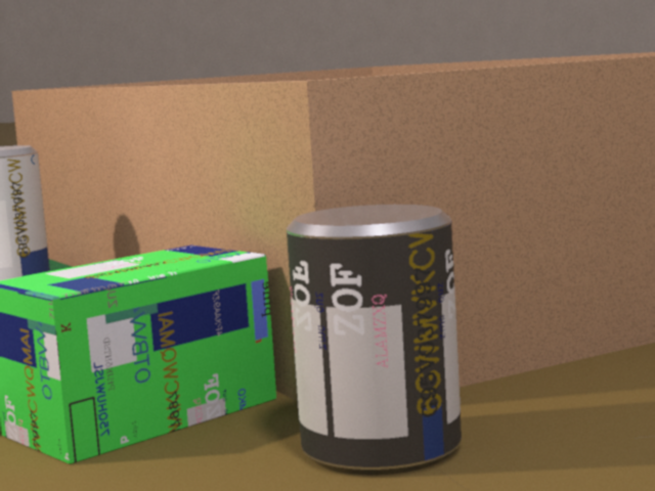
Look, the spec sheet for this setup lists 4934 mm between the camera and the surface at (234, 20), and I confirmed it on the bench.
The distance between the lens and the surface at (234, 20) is 4934 mm.
